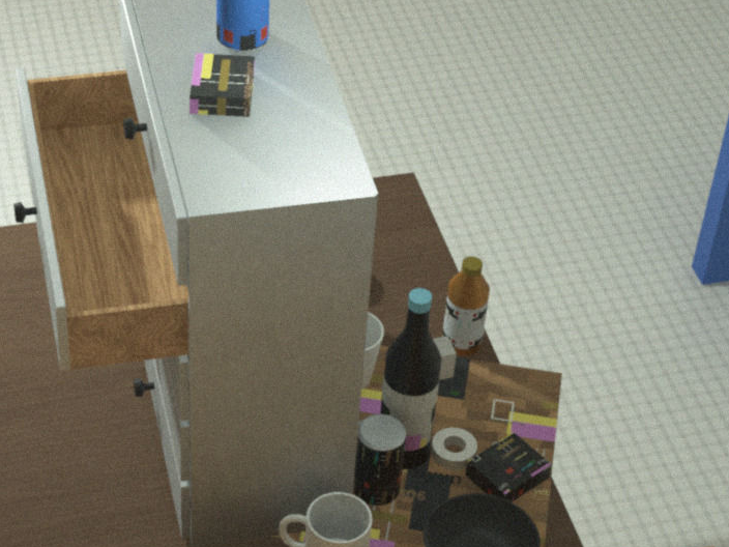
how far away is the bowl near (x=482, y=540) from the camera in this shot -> 2.46 m
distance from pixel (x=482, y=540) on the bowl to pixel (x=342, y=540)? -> 0.19 m
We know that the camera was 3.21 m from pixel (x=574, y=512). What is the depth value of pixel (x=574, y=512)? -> 3.21 m
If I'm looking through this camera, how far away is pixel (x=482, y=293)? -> 2.56 m
